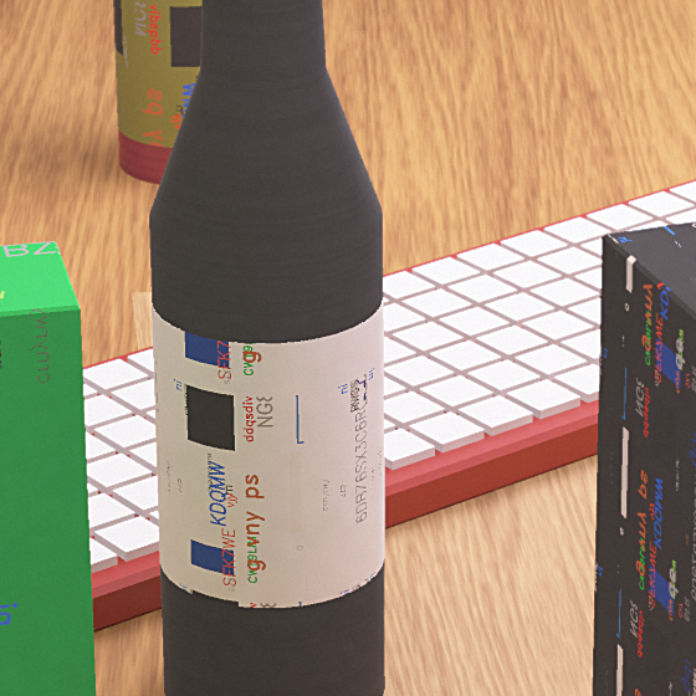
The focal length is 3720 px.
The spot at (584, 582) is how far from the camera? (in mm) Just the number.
1063

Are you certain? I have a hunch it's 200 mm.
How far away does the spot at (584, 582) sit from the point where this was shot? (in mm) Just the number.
1063

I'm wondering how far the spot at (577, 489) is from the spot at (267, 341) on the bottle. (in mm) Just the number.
209

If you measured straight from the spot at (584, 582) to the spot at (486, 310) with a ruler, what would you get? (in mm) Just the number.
163

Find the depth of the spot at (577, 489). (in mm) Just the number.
1118

